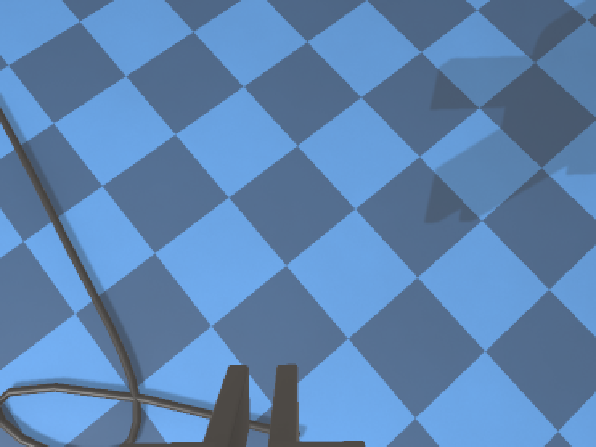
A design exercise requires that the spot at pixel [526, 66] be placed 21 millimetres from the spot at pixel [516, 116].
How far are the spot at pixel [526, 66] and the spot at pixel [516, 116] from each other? Just about 27 millimetres.
